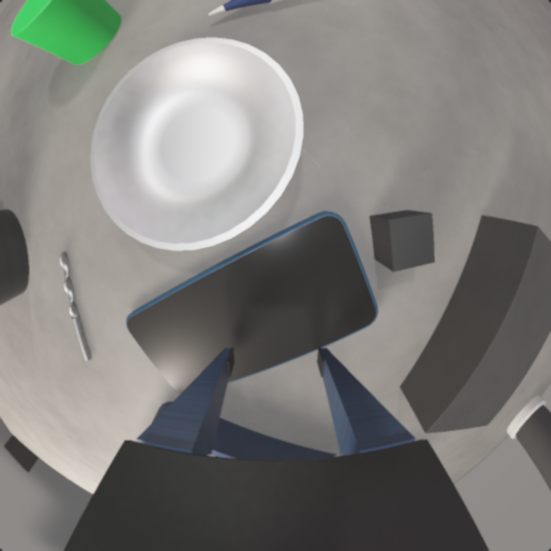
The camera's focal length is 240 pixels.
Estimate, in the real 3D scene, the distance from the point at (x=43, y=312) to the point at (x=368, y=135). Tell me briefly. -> Approximately 11.3 inches.
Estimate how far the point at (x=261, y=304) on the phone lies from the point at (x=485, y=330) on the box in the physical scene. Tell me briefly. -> Looks like 5.2 inches.
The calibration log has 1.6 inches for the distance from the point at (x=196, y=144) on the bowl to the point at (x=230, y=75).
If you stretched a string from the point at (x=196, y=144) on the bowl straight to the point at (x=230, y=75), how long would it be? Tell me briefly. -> No need to estimate: it's 1.6 inches.
